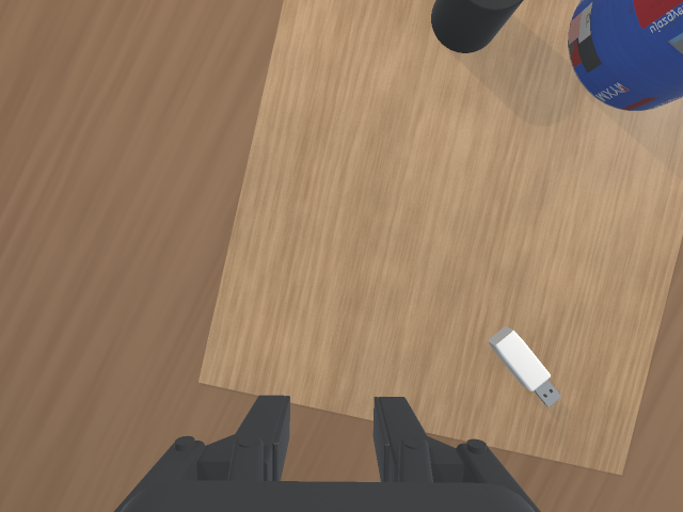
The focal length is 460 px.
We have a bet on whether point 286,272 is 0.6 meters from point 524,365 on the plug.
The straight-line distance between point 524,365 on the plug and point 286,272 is 0.121 meters.
